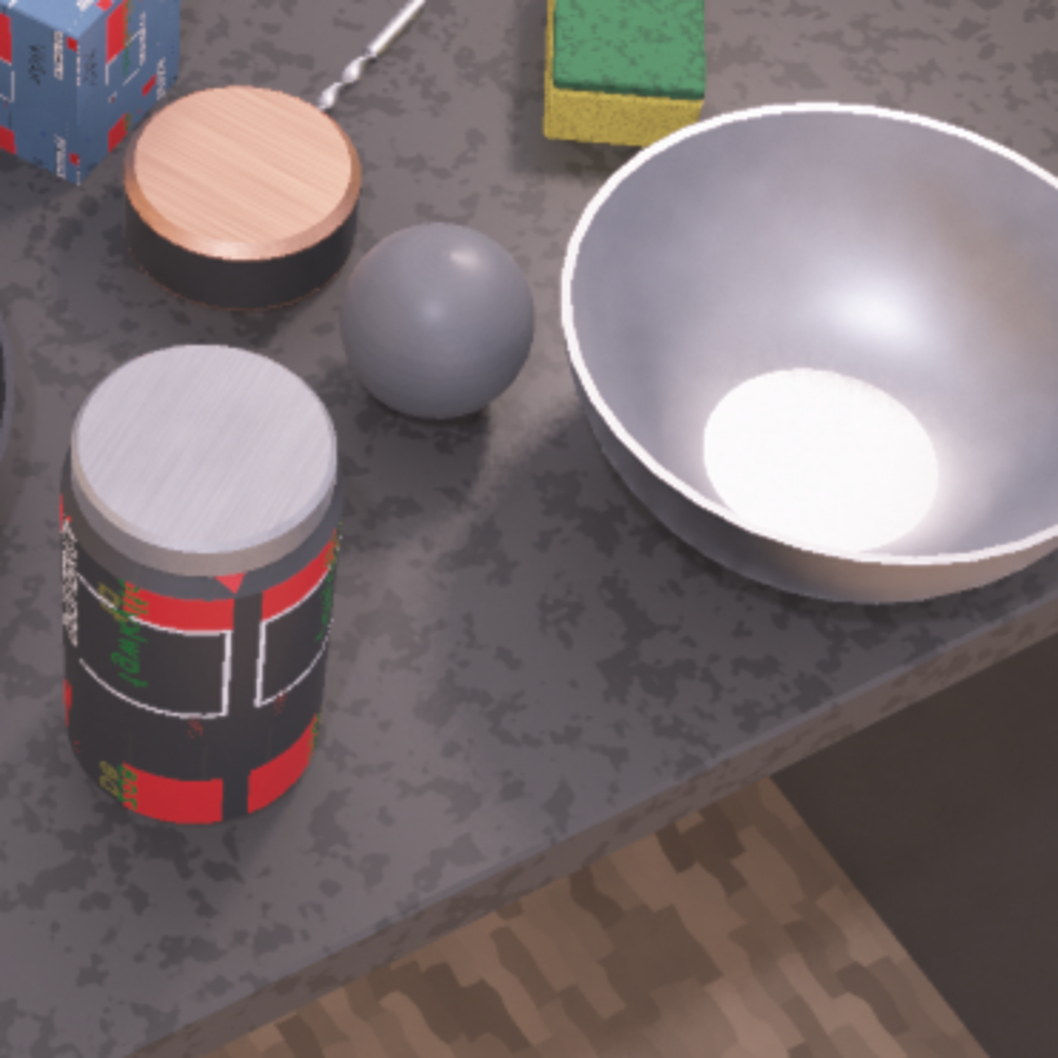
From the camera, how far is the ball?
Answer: ~37 inches
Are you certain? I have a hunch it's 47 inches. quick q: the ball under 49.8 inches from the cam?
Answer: yes
